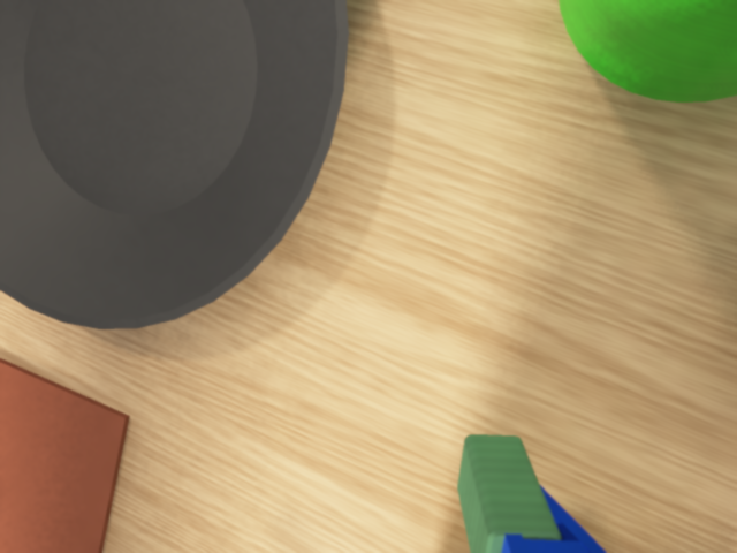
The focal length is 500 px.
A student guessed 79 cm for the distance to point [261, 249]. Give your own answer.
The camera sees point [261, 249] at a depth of 14 cm.
